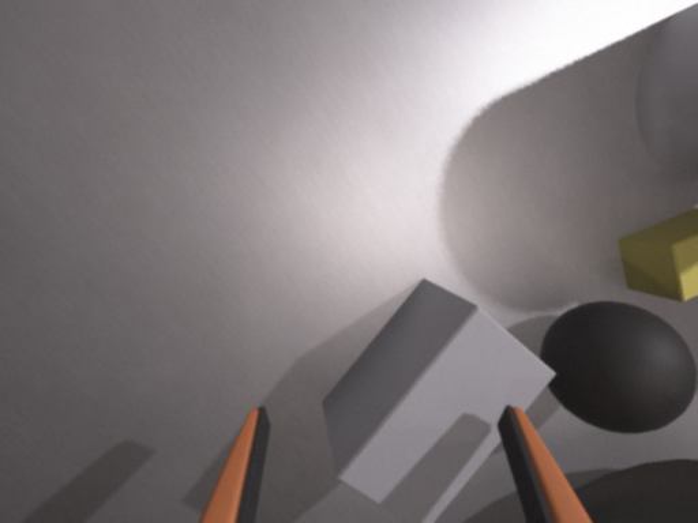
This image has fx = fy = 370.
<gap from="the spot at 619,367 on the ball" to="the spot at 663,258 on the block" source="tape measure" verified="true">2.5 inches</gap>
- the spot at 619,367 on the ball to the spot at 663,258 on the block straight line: 2.5 inches
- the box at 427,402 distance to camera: 5 inches
